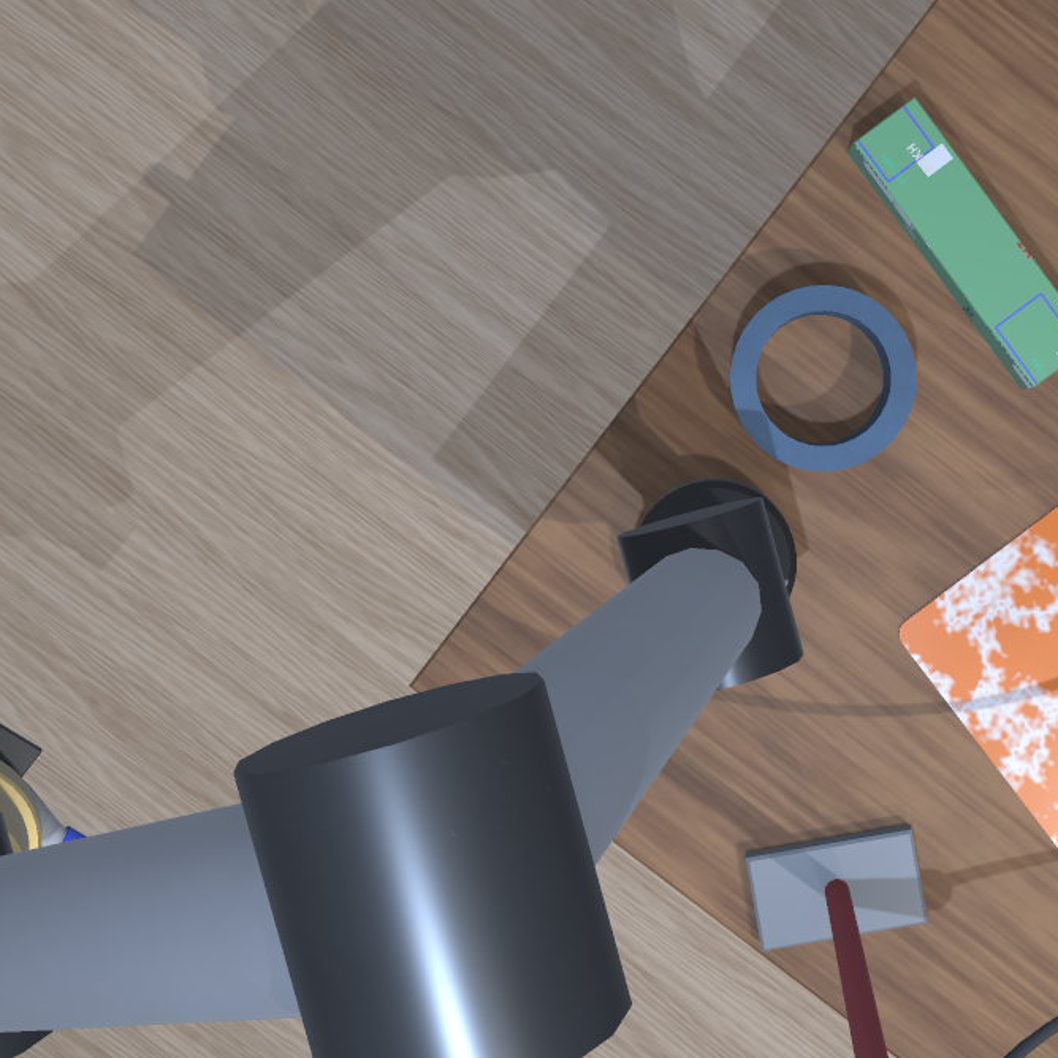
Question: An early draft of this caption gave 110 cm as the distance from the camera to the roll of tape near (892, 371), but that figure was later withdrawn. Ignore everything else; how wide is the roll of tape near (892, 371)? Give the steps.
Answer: Distance ≈ 91.1 cm
Endpoints: (742, 337), (905, 419)
Size in pixels = sqrt((905 - 742)^2 + (419 - 337)^2) = 182 px
Focal length ≈ 1620 px
Real size = distance * size in pixels / focal length = 91.1 * 182 / 1620 = 10.2 cm
